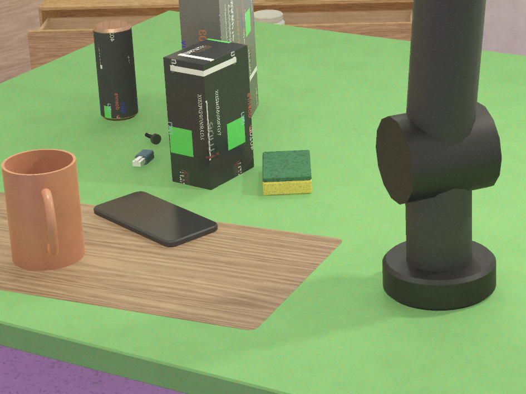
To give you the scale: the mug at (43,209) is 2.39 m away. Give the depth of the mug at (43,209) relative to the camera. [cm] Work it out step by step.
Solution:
Distance from the camera ≈ 239.0 cm (your figure)
No estimate is needed, so the answer is 239.0 cm.
